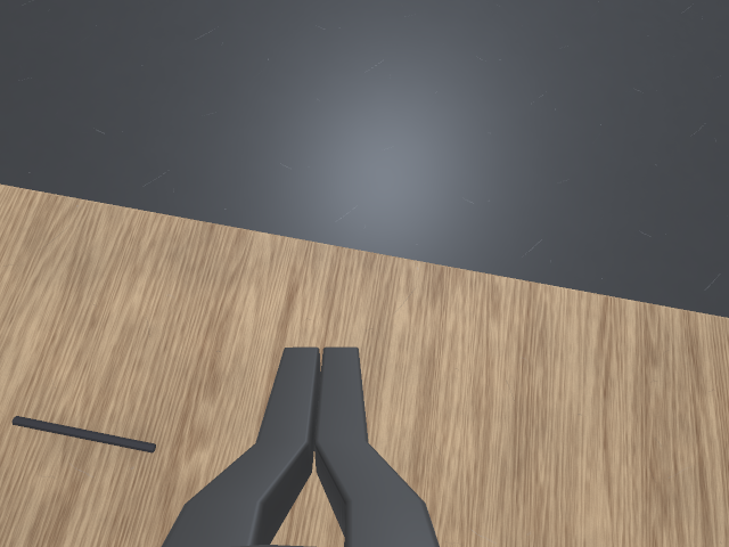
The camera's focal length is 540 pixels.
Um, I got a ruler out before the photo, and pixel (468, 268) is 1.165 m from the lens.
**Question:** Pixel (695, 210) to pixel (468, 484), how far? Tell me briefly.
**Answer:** Straight line: 1.212 m.

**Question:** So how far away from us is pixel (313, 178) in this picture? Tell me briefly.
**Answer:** 1.206 m from the camera.

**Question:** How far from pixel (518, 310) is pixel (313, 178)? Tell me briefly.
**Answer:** 0.88 m

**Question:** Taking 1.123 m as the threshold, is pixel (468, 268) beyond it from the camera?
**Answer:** yes

